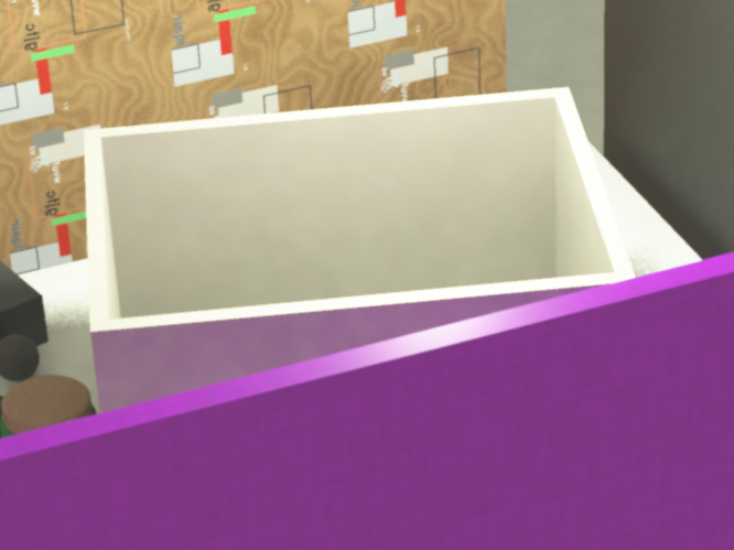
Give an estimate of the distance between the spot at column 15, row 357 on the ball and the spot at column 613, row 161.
approx. 0.66 metres
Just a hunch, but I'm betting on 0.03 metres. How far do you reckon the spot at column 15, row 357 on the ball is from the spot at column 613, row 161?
approx. 0.66 metres
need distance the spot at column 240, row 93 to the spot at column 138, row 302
approx. 0.46 metres
